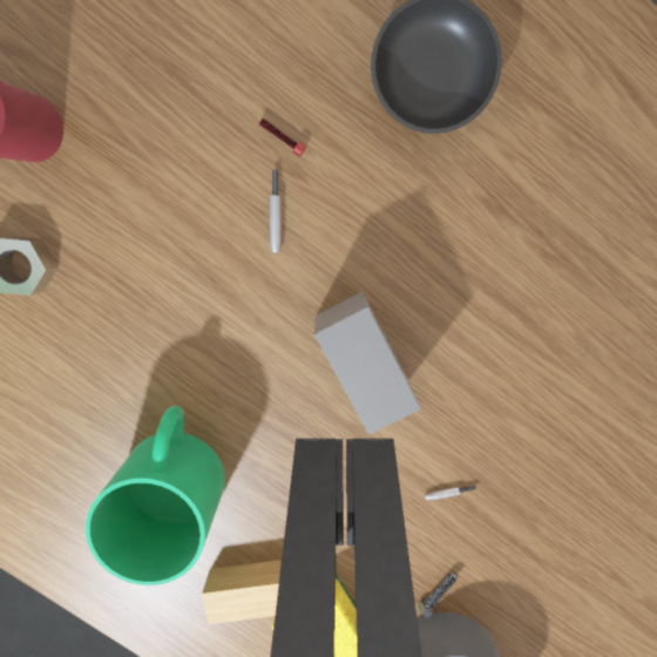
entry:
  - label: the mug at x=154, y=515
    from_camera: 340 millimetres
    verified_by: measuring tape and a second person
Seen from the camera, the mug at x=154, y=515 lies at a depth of 340 millimetres.
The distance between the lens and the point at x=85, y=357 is 322 millimetres.
